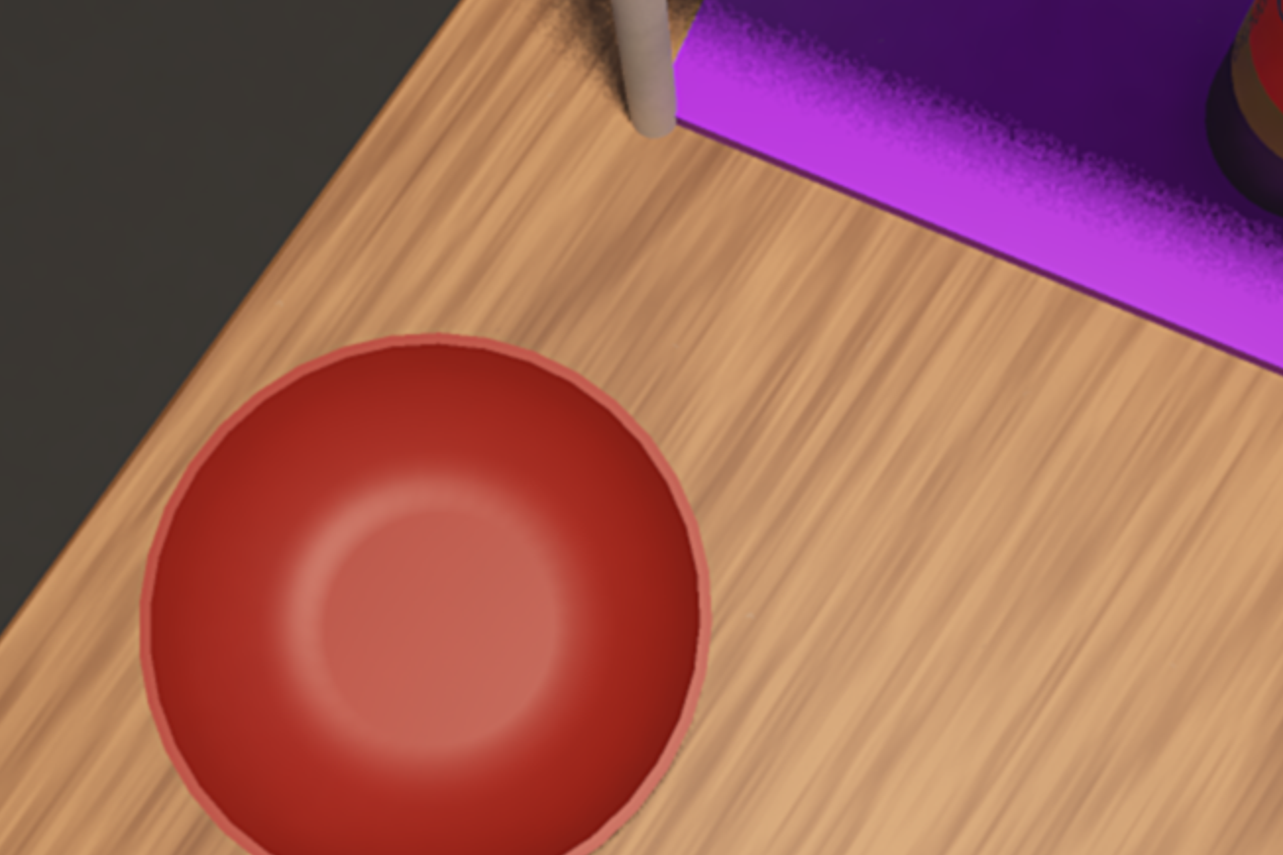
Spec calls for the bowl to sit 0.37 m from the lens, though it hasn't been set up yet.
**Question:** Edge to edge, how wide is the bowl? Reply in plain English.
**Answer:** It's about 0.15 m across.

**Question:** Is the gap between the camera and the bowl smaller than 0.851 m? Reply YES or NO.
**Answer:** YES.

